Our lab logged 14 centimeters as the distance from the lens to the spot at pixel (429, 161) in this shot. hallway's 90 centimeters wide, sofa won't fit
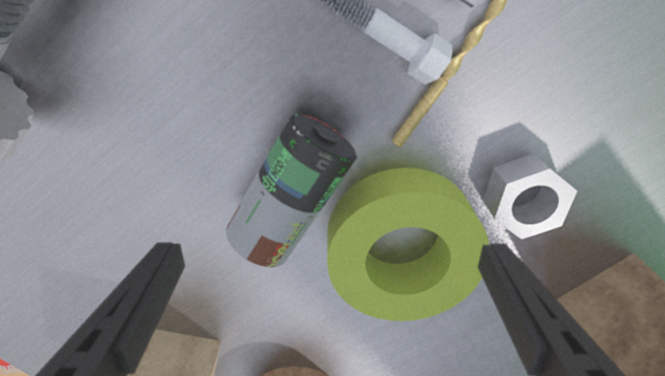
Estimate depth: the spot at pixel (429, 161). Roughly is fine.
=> 14 centimeters
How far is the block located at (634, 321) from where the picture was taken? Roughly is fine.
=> 14 centimeters
